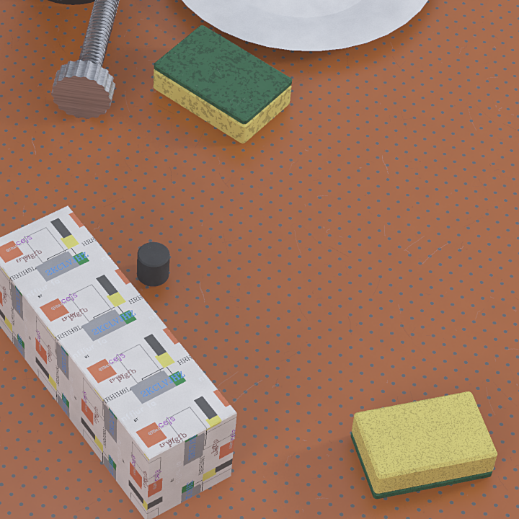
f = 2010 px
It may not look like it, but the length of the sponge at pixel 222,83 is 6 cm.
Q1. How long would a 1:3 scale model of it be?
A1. 2 cm.

